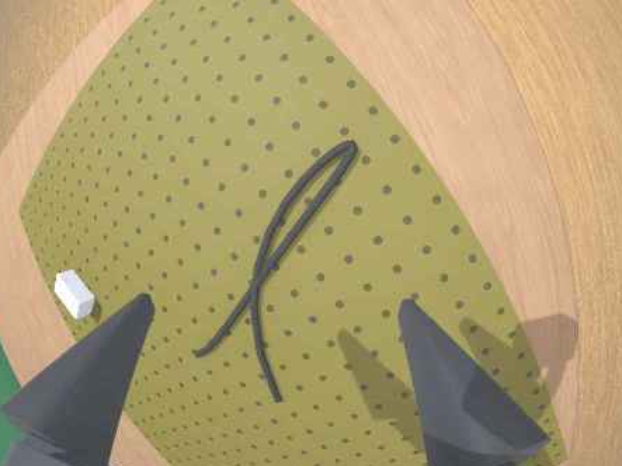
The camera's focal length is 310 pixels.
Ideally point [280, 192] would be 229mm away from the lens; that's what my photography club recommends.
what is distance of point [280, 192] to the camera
approx. 206mm

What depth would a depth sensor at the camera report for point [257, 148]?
approx. 204mm

